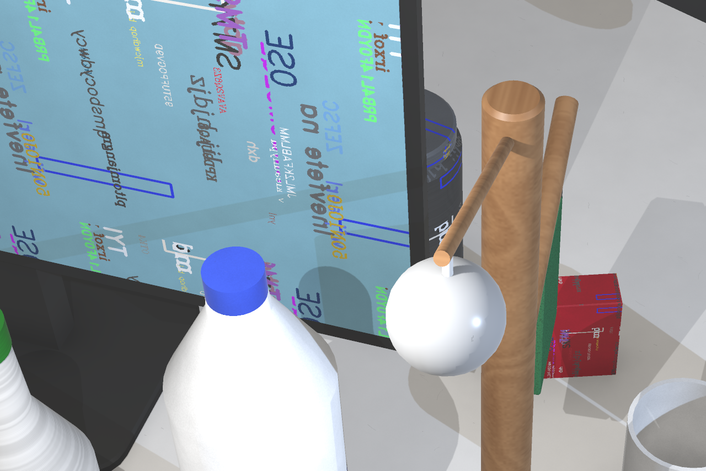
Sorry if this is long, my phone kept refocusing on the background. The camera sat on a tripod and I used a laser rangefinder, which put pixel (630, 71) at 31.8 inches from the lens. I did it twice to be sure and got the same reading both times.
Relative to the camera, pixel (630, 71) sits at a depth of 31.8 inches.
